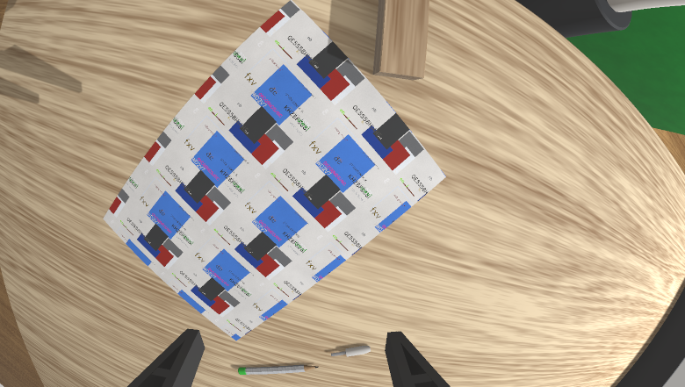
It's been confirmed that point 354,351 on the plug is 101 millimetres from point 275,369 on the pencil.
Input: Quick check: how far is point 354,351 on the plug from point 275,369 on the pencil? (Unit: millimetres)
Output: 101 millimetres
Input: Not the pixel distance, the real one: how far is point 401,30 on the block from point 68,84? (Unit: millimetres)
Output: 332 millimetres
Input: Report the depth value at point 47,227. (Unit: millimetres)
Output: 256 millimetres
